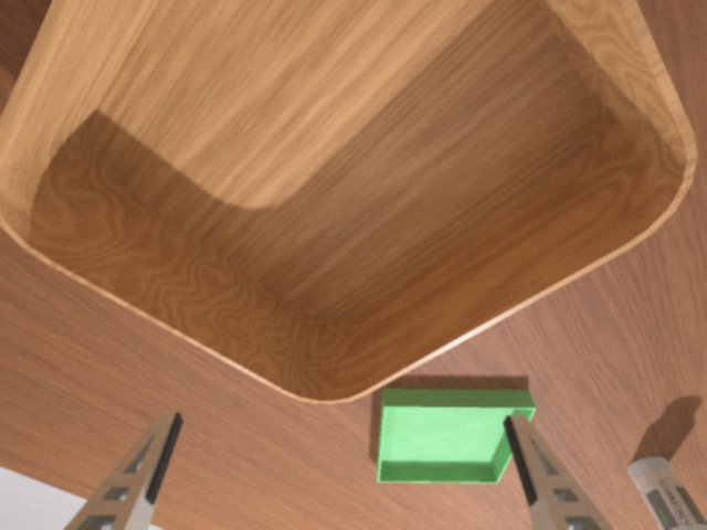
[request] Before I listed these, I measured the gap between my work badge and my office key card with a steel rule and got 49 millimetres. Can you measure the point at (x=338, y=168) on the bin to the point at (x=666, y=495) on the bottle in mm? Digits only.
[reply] 528
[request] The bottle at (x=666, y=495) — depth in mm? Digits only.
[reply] 436
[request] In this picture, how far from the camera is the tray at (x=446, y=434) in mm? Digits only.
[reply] 434
